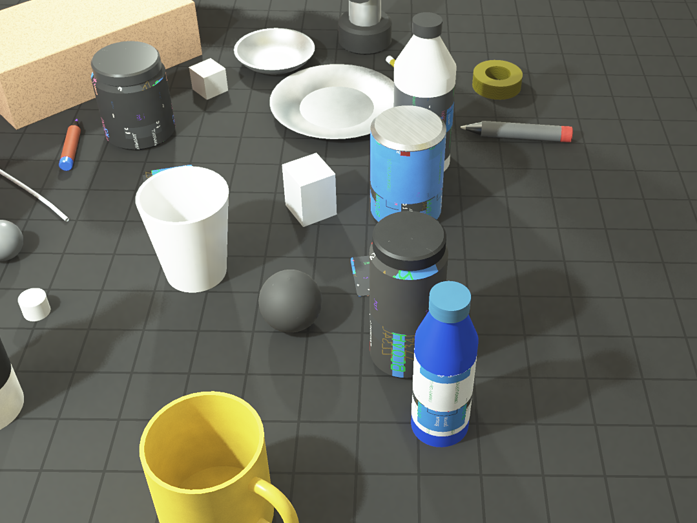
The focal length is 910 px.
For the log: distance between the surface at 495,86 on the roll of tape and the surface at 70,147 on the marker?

Approximately 496 millimetres.

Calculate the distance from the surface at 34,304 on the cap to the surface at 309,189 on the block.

Straight line: 277 millimetres.

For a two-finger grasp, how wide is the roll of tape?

60 millimetres wide.

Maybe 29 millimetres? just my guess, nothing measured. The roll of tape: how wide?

60 millimetres

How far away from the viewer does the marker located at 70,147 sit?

Depth: 1000 millimetres.

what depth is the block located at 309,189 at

The block located at 309,189 sits about 907 millimetres away.

